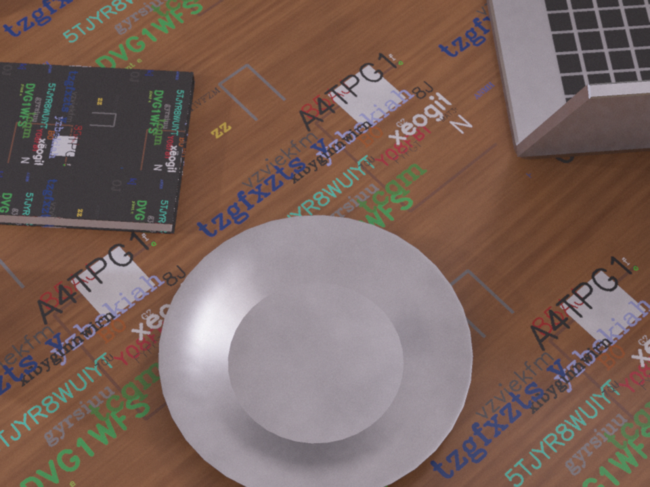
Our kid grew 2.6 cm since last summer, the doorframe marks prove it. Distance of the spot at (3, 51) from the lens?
97 cm
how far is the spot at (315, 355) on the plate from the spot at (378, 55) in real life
24.6 cm
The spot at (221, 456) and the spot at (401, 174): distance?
24.2 cm
